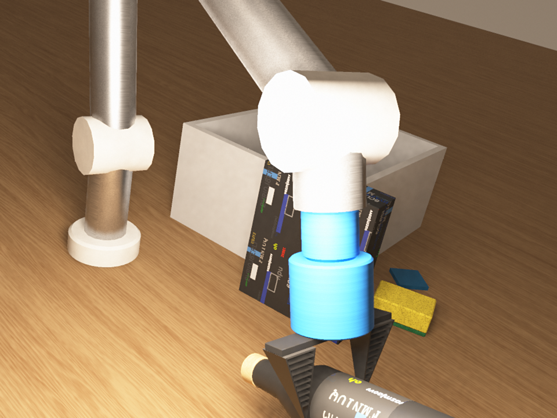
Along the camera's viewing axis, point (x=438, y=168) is 115.8 centimeters out.
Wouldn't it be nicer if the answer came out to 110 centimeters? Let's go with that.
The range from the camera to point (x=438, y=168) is 115.8 centimeters.
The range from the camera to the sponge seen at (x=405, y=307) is 86.4 centimeters.
